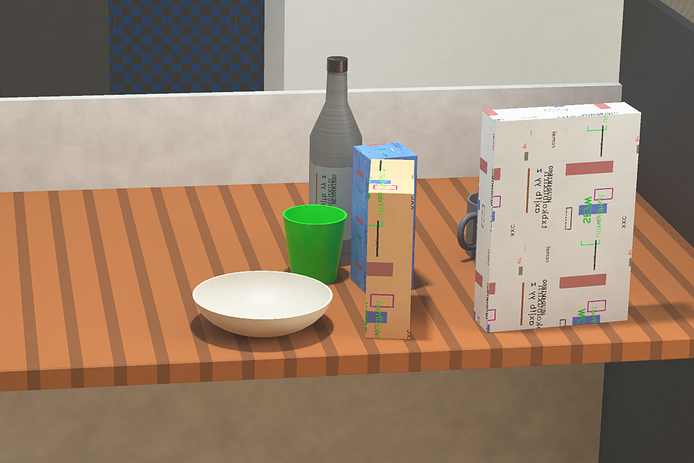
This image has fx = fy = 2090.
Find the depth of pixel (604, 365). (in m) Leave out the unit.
3.63

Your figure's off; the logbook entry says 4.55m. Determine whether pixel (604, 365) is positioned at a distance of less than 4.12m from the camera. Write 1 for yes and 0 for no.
0

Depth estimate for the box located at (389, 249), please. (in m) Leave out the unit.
3.42

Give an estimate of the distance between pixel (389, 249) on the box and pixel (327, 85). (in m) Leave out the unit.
0.44

